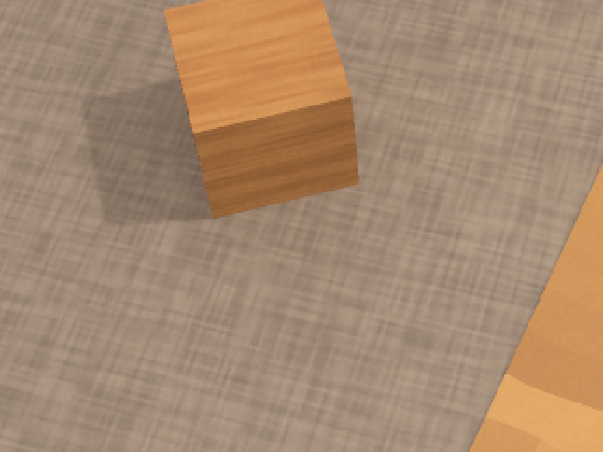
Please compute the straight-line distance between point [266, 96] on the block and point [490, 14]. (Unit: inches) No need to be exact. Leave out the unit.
5
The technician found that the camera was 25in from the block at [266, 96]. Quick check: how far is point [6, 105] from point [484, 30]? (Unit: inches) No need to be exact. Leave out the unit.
8
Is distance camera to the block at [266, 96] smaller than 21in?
Nope.
